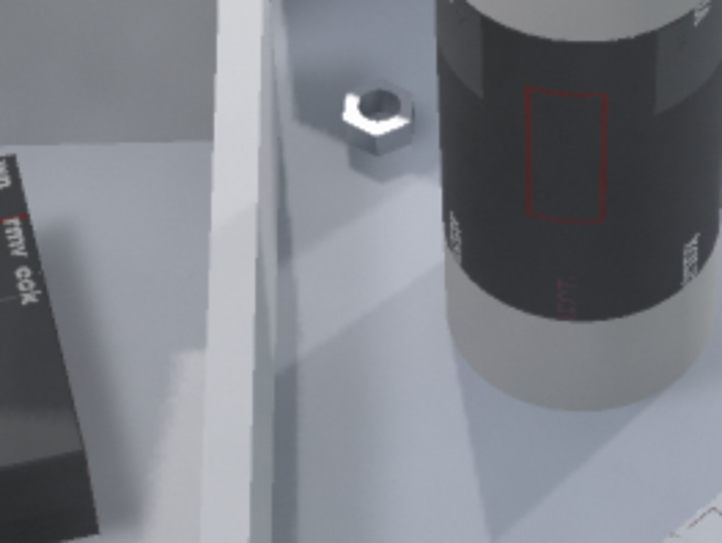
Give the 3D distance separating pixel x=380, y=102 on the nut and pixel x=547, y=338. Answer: 122 mm.
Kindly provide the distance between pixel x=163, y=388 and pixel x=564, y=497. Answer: 116 mm.
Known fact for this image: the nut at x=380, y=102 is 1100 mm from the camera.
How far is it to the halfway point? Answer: 550 mm.
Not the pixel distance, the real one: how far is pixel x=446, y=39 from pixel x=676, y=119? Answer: 64 mm.
